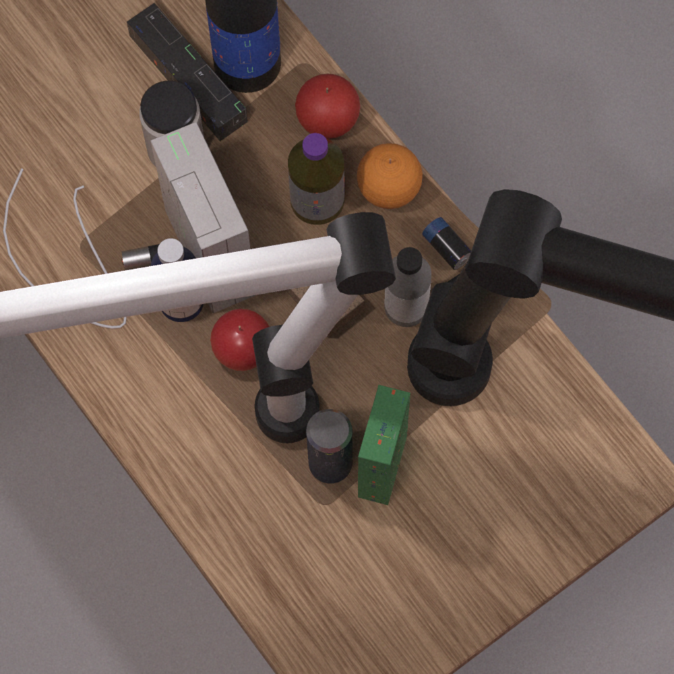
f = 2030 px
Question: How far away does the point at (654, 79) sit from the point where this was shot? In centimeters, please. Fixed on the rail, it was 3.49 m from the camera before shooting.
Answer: 349 centimeters

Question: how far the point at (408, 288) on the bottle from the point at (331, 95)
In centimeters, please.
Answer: About 30 centimeters

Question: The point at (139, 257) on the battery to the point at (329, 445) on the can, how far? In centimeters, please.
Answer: About 38 centimeters

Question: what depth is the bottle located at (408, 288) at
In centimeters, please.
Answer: About 240 centimeters

